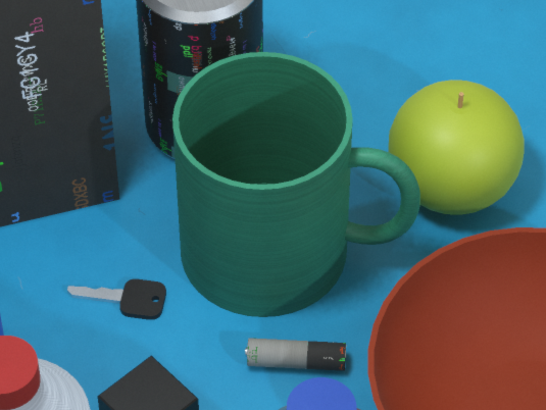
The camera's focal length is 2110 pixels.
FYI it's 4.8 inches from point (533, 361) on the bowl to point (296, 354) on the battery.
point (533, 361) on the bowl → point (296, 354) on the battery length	4.8 inches
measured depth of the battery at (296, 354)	42.4 inches
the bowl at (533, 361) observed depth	42.7 inches
